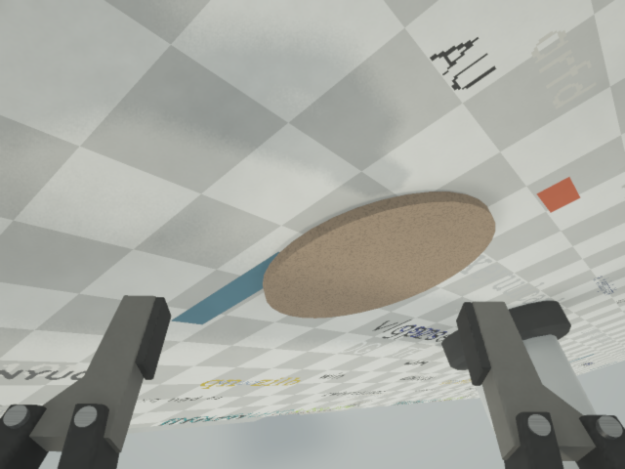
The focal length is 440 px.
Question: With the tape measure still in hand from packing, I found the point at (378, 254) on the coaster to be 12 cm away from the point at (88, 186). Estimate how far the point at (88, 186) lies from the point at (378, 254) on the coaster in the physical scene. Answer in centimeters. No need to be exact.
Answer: 12

